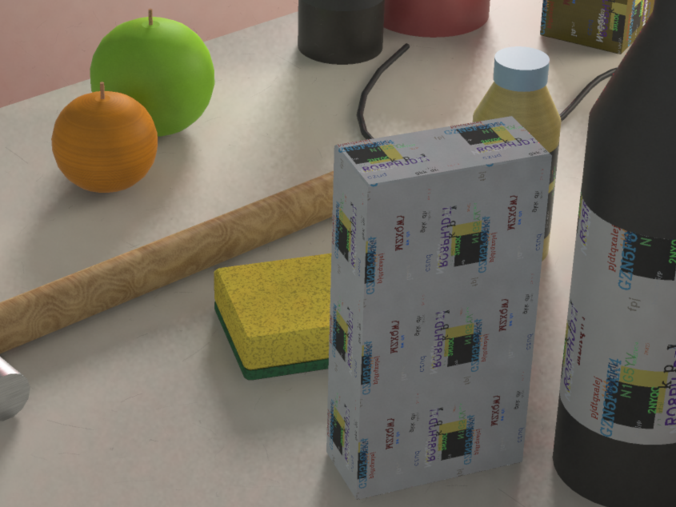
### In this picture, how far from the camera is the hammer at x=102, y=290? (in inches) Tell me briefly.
39.1 inches from the camera.

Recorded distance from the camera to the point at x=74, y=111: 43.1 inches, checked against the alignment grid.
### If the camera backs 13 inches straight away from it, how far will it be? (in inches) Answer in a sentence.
That would be 56.1 inches.

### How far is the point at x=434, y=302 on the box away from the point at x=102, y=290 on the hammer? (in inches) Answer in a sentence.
I get 9.2 inches.

